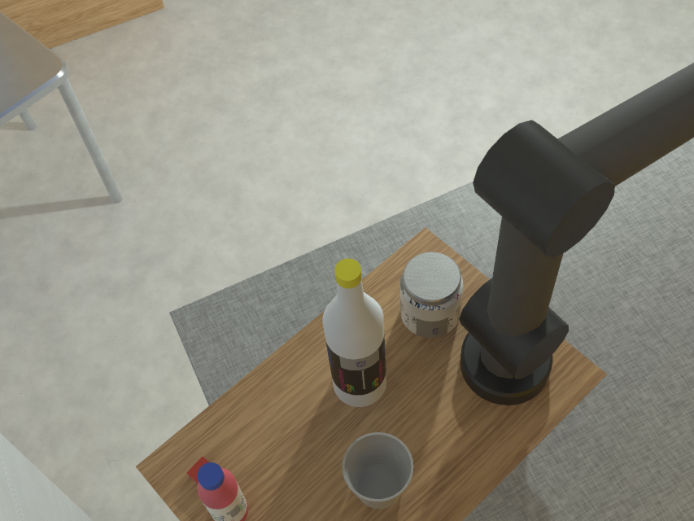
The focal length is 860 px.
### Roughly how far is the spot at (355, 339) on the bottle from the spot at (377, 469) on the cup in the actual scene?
Roughly 216 millimeters.

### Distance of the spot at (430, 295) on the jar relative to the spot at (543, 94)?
They're about 1338 millimeters apart.

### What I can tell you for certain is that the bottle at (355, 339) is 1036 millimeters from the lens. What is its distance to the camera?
I'll go with the given 1036 millimeters.

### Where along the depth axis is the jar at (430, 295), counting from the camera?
It's 1167 millimeters away.

